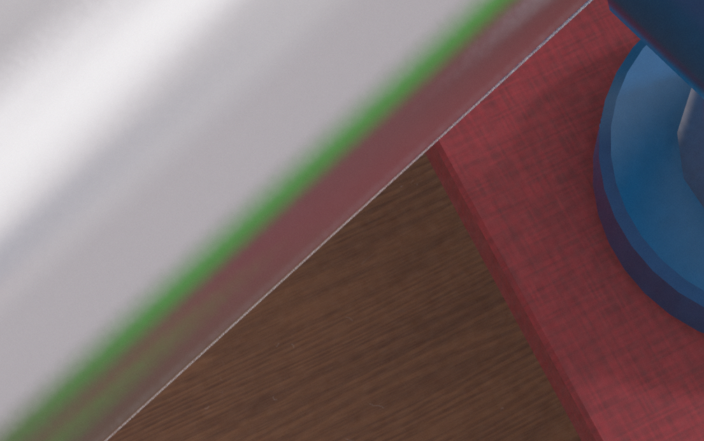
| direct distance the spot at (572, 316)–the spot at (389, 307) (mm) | 712 |
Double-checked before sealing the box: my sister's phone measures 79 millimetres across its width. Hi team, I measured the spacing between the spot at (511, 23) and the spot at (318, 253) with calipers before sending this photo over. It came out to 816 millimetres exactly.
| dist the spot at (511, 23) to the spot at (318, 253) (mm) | 816 |
